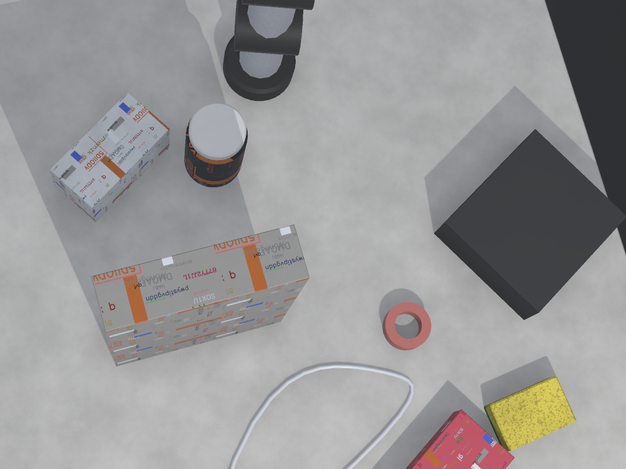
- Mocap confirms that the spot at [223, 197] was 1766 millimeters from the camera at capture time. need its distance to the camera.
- The answer is 1766 millimeters.
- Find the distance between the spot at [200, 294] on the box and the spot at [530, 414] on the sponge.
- It comes to 573 millimeters.
